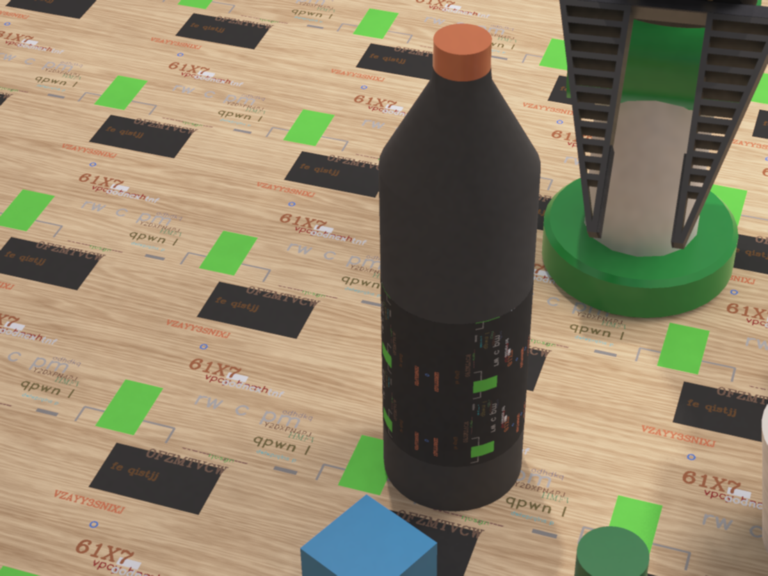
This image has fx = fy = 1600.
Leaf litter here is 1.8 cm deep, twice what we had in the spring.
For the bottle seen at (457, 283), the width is 9 cm.
